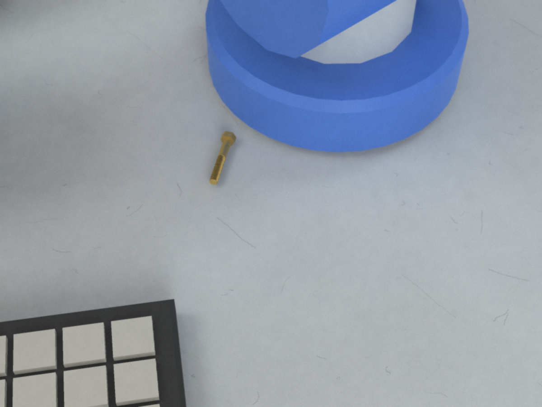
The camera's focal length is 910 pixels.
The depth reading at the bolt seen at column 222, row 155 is 17 inches.
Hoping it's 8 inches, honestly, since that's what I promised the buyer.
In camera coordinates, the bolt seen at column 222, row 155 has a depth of 17 inches.
